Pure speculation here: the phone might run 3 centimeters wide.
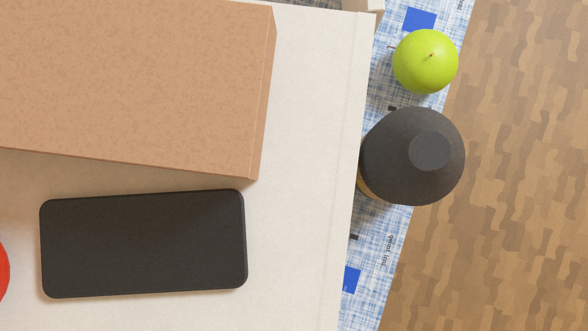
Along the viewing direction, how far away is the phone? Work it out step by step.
Real size ≈ 7.5 cm
Opposite edges: (140, 193), (146, 293)
Apparent size = sqrt((146 - 140)^2 + (293 - 193)^2) = 100 px
Focal length ≈ 680 px
Depth = focal length * real size / apparent size = 680 * 7.5 / 100 = 51.0 cm
